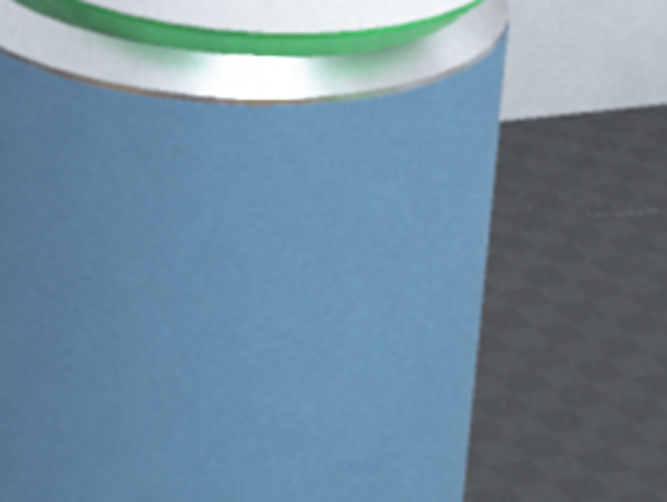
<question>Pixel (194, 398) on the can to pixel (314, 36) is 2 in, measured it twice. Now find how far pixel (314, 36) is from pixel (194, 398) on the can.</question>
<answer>2 in.</answer>
